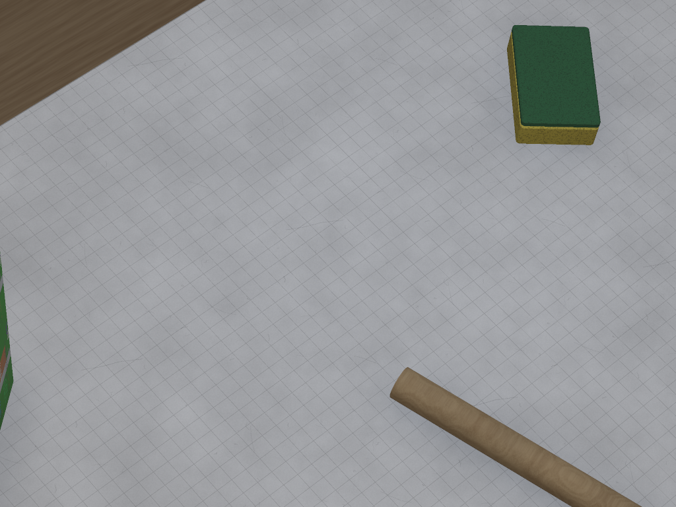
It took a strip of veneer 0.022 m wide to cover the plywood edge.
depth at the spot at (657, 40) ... 1.6 m
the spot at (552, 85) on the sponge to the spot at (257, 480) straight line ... 0.4 m
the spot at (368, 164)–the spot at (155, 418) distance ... 0.3 m
